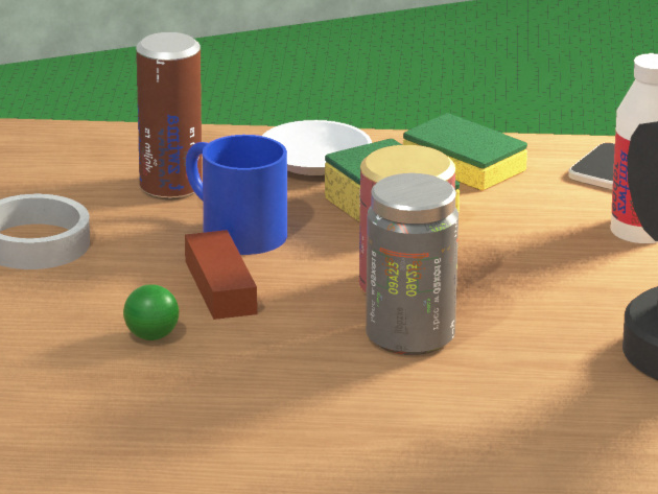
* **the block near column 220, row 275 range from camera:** 2.37 m
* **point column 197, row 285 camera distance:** 2.41 m
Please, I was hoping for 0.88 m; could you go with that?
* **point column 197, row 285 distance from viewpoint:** 2.41 m
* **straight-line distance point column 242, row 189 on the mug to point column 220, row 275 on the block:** 0.09 m
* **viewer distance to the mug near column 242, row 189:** 2.43 m
